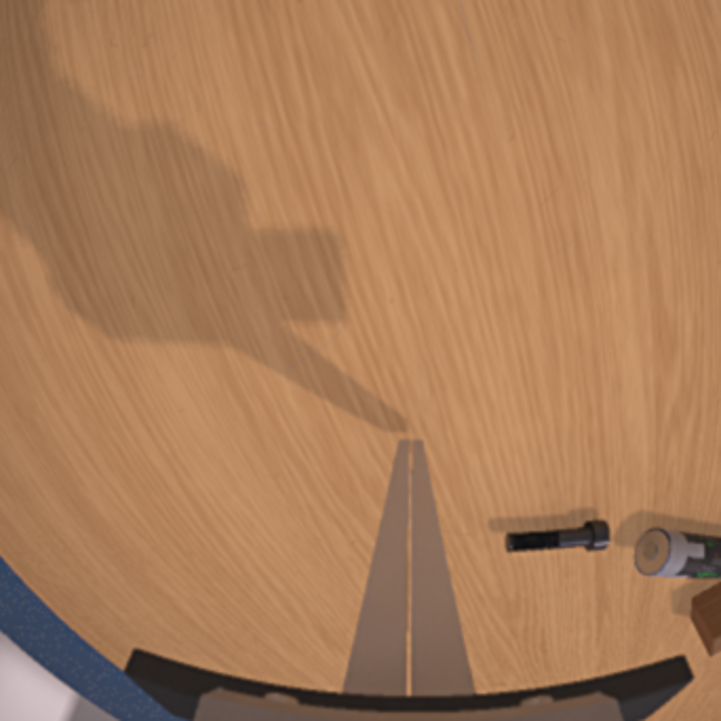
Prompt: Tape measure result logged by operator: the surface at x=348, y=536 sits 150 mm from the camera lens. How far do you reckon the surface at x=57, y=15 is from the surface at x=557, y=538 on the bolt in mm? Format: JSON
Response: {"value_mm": 233}

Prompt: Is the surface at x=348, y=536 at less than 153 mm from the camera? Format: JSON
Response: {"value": true}

